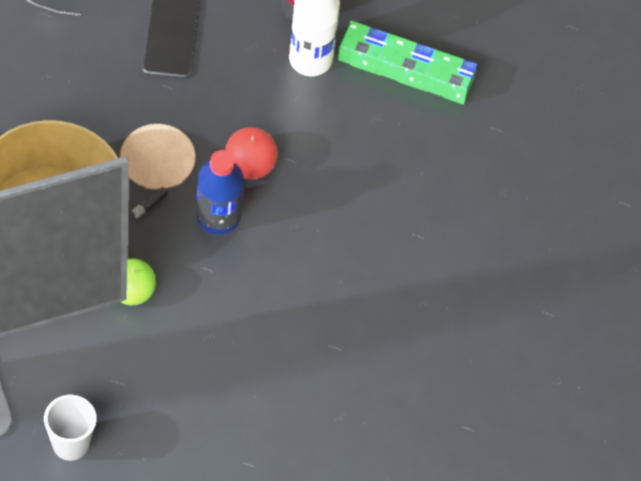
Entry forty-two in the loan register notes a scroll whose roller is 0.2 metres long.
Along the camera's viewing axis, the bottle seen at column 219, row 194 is 3.8 metres out.
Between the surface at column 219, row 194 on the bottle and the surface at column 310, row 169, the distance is 0.2 metres.
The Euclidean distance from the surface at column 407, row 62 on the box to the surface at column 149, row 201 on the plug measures 0.4 metres.
